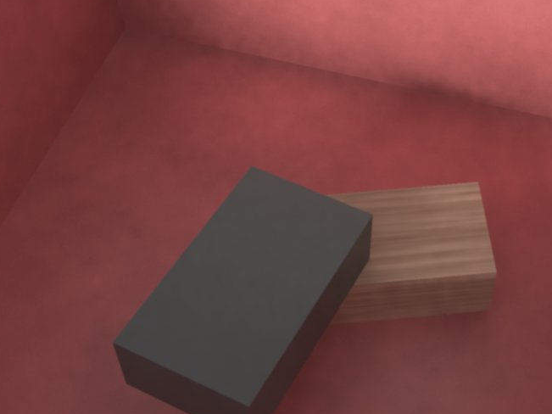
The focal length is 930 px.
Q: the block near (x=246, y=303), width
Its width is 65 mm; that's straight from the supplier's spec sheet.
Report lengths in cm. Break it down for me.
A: True span = 6.5 cm (given)
Answer: 6.5 cm
